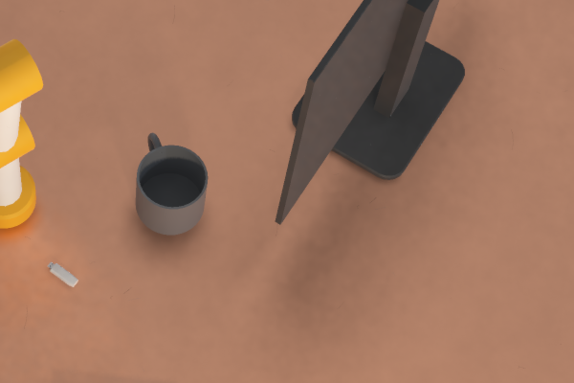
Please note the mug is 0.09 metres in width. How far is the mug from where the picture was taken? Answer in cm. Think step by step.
True size ≈ 9.0 cm (your figure)
Opposite edges: (136, 180), (205, 190)
Size in the image = √((205 − 136)² + (190 − 180)²) = 70 px
Focal length ≈ 1580 px
Depth = focal length × true size / size in the image = 1580 × 9.0 / 70 = 203.1 cm
